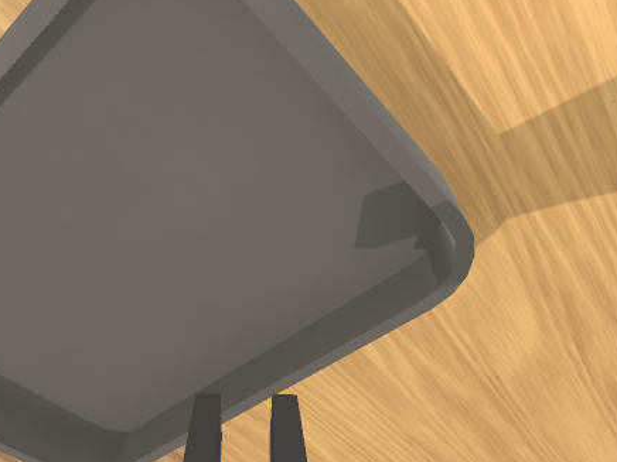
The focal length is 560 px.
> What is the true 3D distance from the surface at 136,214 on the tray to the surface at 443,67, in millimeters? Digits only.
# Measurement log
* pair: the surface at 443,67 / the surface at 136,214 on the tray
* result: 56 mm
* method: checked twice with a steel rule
56
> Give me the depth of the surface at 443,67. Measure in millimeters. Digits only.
88
